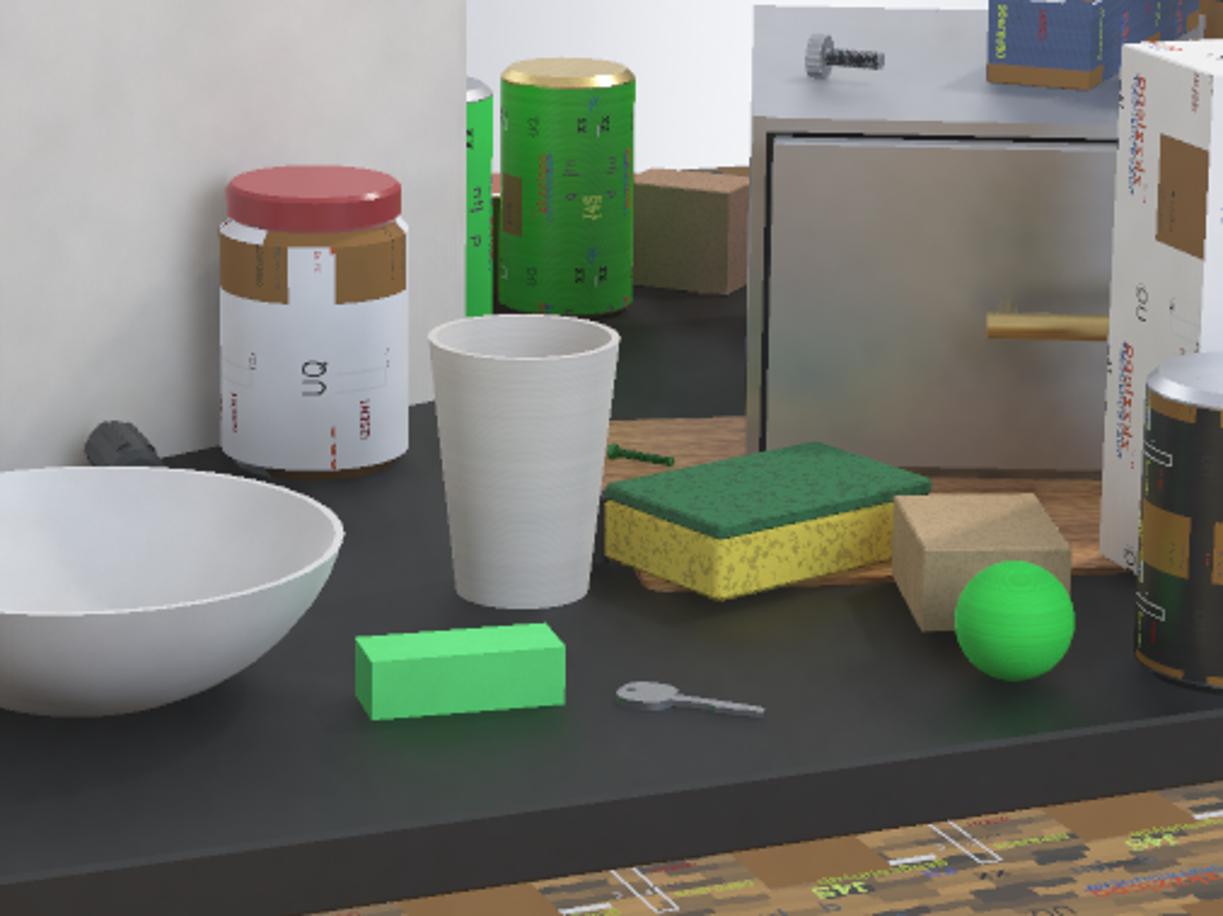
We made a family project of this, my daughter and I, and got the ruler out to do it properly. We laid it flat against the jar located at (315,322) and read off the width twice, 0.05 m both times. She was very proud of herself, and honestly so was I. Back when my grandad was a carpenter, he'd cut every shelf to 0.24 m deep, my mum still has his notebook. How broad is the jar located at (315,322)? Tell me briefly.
0.05 m

